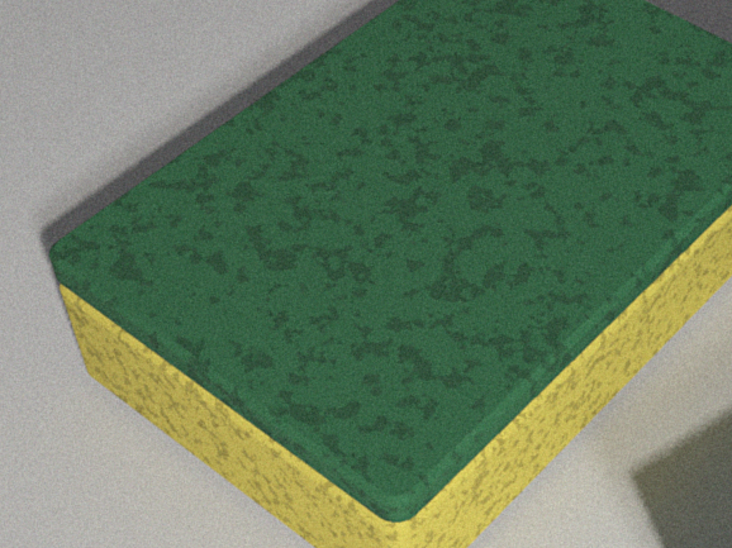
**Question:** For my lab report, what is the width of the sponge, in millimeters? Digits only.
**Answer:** 75

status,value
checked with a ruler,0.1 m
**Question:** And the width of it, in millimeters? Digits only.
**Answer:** 100

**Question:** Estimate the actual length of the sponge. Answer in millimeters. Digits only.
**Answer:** 149

